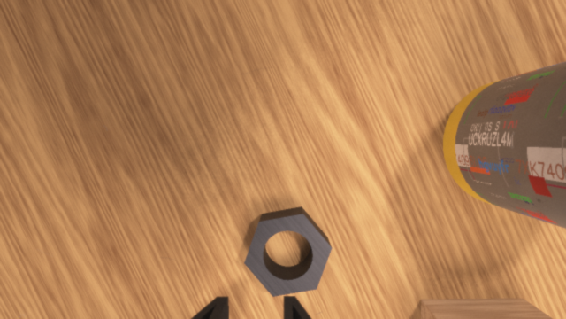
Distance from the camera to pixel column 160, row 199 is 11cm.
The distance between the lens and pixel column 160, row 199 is 11cm.
